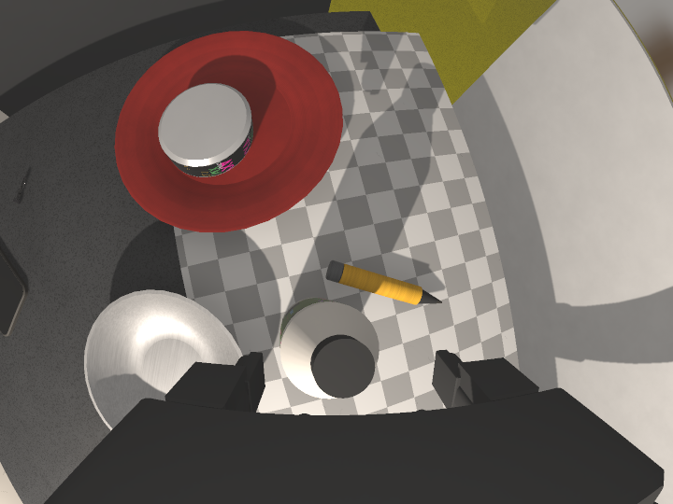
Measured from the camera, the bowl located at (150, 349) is 24 cm away.
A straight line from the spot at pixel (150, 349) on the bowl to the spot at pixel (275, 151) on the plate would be 21.6 cm long.
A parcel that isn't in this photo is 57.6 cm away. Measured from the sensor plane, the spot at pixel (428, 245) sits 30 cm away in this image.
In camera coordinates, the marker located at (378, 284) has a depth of 26.8 cm.
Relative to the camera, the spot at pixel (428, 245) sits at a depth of 30 cm.
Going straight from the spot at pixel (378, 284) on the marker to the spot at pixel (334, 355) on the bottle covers 13.3 cm.
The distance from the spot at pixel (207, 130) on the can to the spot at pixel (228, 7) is 35.2 cm.
